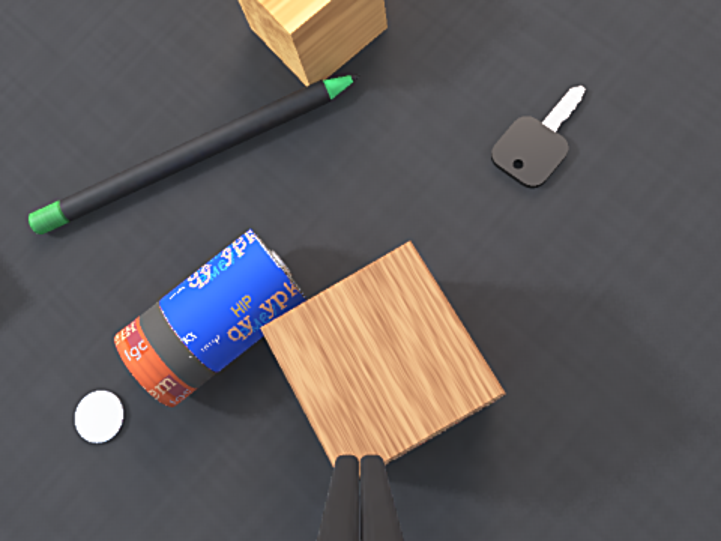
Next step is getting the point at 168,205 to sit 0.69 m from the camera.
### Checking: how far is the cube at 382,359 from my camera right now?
0.197 m

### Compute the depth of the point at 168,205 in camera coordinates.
0.273 m

